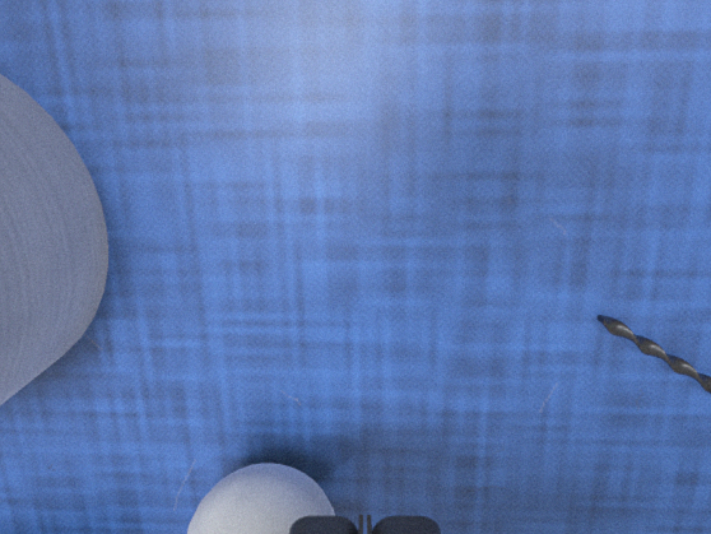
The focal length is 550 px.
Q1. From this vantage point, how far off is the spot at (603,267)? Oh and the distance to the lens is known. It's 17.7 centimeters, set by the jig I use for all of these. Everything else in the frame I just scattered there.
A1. 17.7 centimeters.

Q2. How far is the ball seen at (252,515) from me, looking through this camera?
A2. 17 centimeters.

